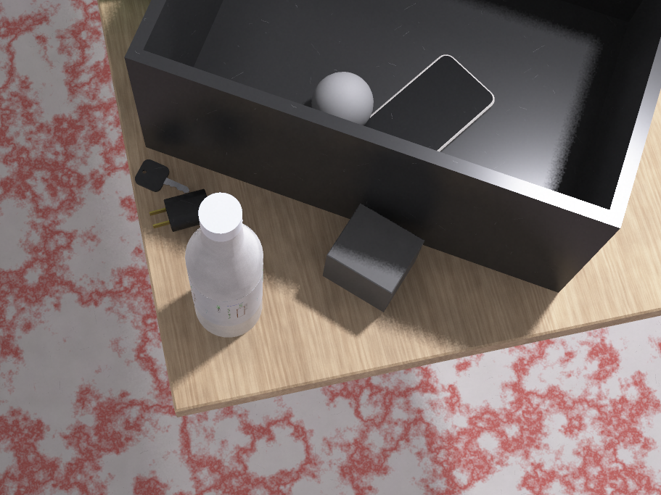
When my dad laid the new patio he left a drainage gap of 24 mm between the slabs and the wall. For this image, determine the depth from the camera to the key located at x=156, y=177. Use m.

0.972

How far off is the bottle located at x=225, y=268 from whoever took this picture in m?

0.777

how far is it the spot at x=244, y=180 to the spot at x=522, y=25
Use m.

0.314

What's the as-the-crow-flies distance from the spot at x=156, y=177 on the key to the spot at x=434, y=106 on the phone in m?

0.268

